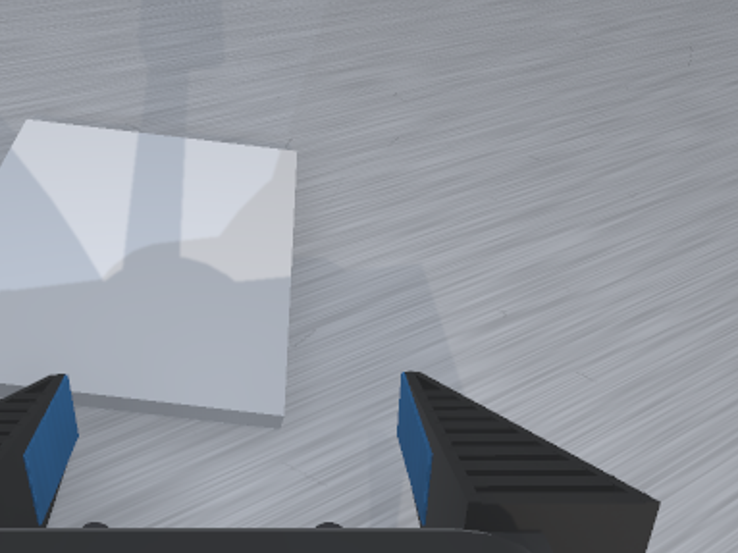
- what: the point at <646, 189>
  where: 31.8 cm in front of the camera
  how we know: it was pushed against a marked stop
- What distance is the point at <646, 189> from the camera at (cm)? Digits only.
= 31.8
